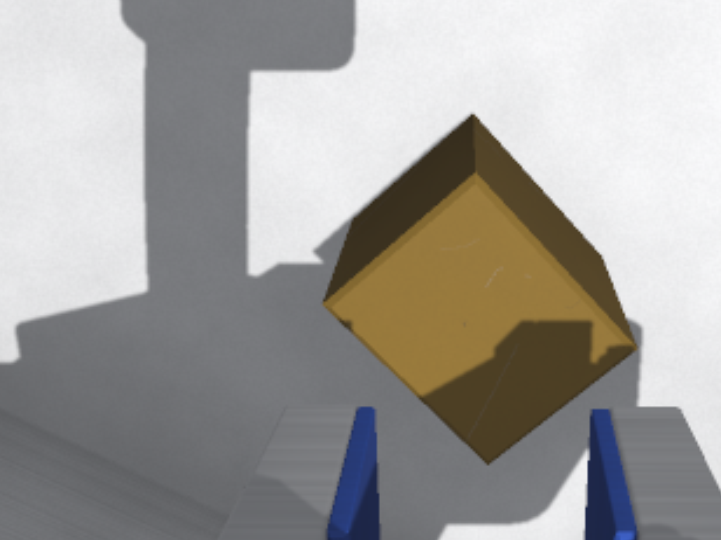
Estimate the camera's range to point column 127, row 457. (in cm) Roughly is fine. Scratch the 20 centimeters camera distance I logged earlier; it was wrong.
Approx. 23 centimeters.

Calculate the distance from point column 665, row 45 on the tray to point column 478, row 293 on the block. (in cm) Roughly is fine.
Approx. 7 centimeters.

